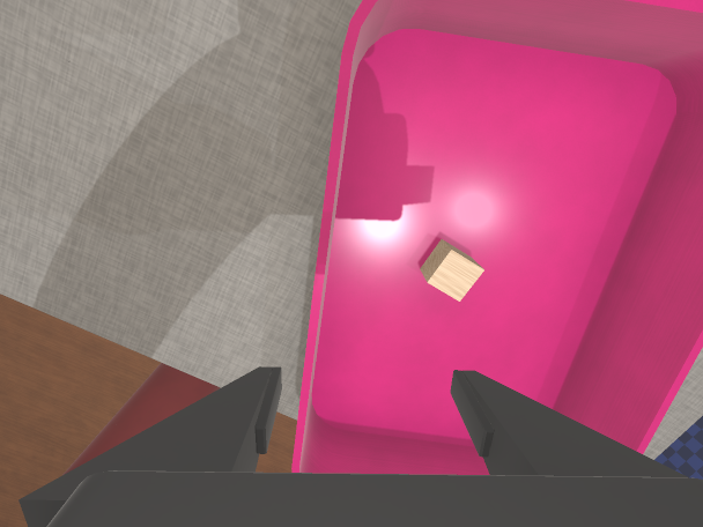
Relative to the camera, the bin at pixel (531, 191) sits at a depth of 0.235 meters.
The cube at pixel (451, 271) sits 0.225 meters from the camera.
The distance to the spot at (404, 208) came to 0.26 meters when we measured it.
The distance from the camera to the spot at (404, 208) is 0.26 meters.
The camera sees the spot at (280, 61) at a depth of 0.232 meters.
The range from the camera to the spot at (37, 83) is 0.236 meters.
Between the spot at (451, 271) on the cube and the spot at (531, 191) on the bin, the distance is 0.083 meters.
